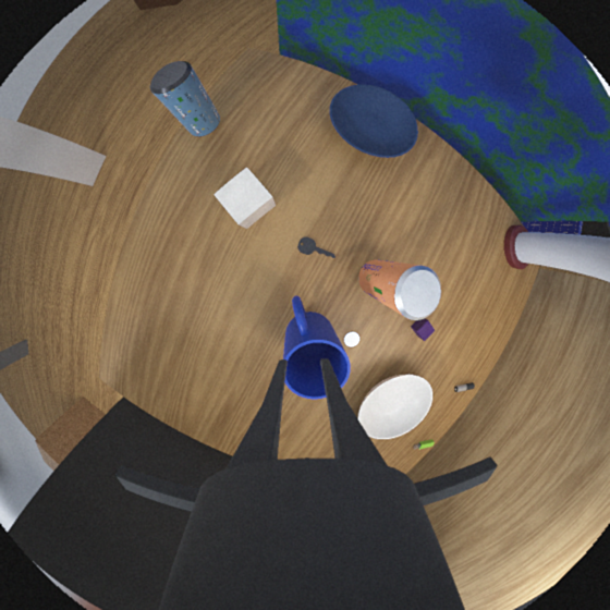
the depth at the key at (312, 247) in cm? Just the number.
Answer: 31.3
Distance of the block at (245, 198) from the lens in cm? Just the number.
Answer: 24.9
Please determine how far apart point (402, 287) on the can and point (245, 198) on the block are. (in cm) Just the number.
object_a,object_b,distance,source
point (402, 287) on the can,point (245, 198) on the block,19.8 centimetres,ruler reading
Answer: 19.8
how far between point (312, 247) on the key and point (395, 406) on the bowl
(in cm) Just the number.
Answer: 31.7
